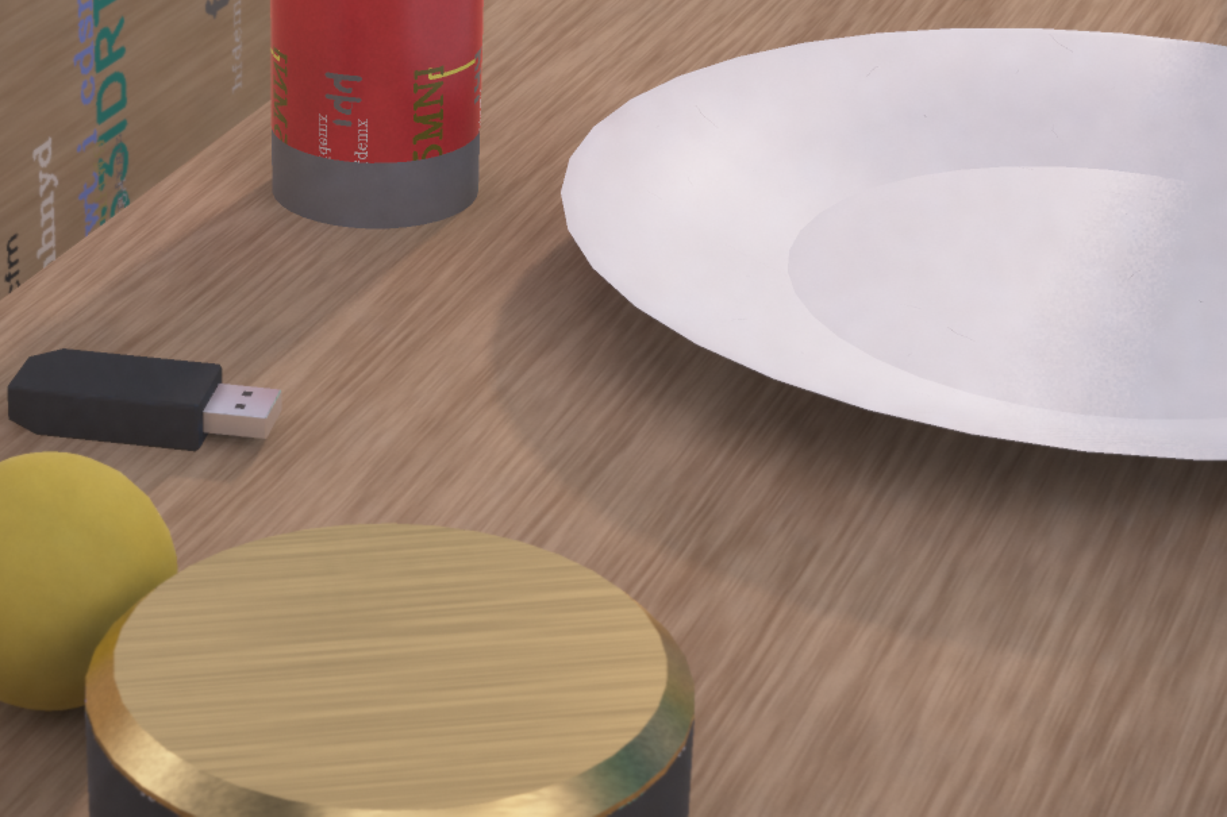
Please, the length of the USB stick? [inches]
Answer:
2 inches
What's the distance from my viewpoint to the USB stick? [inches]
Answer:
22.3 inches
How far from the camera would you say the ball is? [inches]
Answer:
18.3 inches
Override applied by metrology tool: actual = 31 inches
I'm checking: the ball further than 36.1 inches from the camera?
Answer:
no
